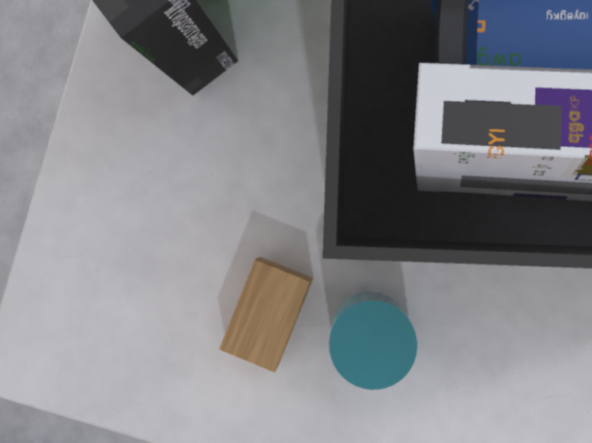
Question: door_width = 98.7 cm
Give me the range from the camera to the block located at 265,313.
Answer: 54 cm.

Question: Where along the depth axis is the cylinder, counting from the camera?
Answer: 50.3 cm.

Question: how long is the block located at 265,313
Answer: 6.3 cm.

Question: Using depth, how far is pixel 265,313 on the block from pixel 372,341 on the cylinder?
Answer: 7.5 cm.

